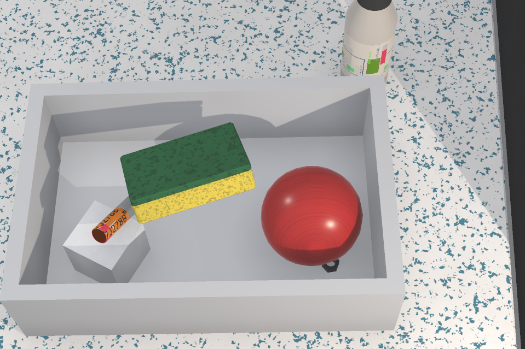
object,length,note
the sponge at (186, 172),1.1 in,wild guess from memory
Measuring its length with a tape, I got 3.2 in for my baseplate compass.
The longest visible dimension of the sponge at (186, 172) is 3.8 in.
